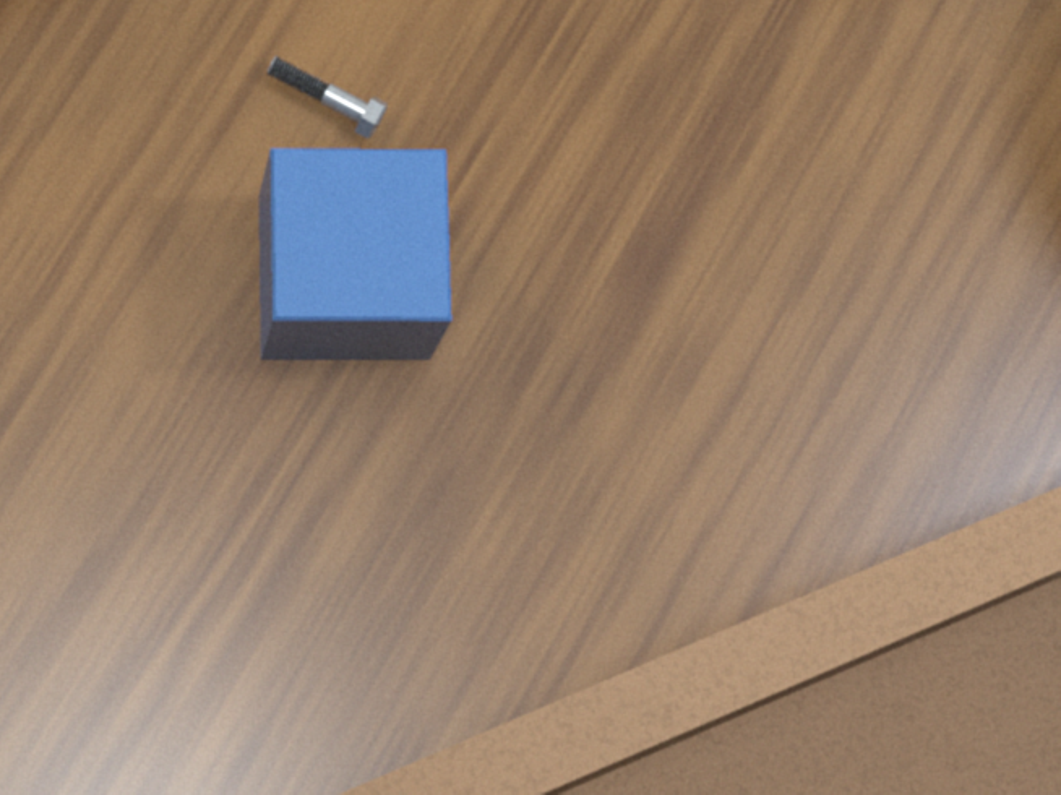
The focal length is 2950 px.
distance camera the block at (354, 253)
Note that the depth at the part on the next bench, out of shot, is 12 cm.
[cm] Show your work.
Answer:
Real size ~ 3.0 cm
Edge pixels: (260, 253), (448, 253)
Size in pixels = 448 - 260 = 188 px
Distance from the camera = focal length * real size / size in pixels = 2950 * 3.0 / 188 = 47.1 cm
